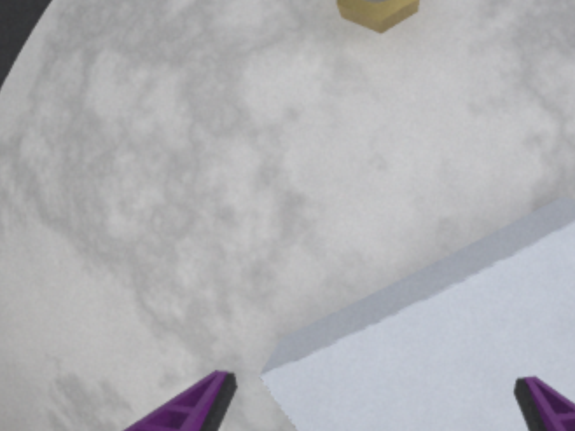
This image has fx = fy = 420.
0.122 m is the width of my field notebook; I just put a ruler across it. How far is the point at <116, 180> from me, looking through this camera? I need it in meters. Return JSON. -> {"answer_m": 0.242}
